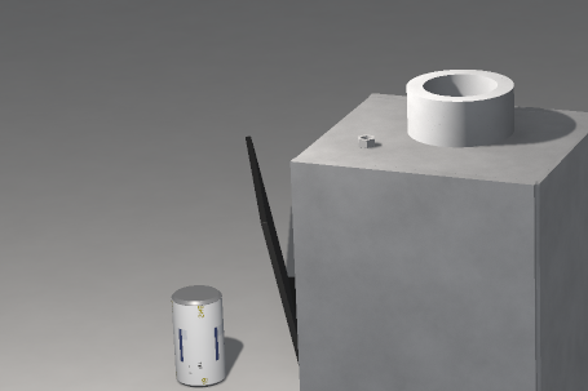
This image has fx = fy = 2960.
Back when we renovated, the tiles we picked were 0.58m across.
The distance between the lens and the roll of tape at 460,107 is 2.95m.
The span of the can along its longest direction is 0.13m.
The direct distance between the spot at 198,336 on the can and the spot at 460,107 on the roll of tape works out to 0.99m.
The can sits 3.85m from the camera.
